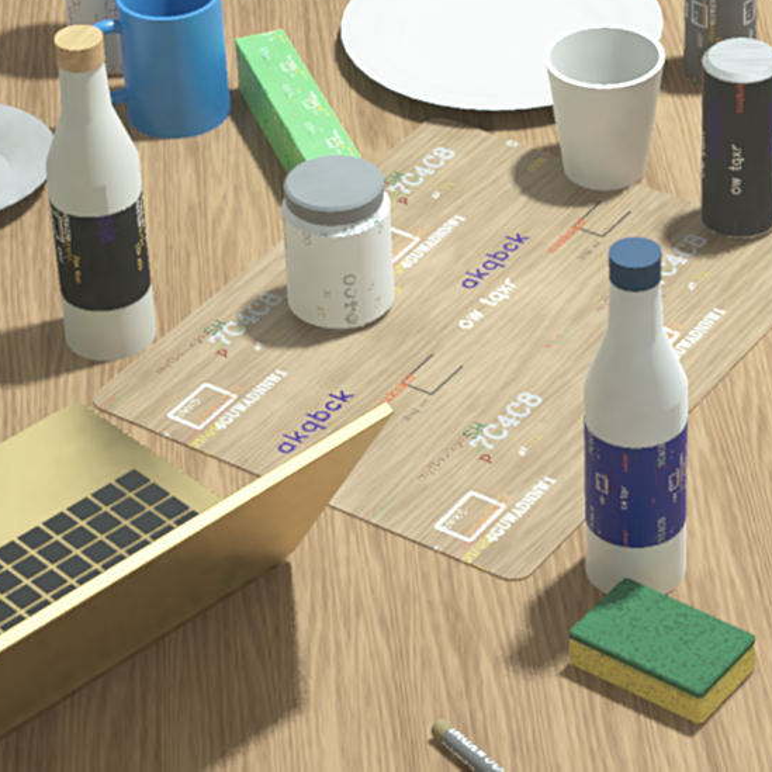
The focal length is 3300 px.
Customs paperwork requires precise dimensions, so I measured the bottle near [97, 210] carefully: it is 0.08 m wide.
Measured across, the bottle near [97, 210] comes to 0.08 m.
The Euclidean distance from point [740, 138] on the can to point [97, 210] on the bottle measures 0.6 m.
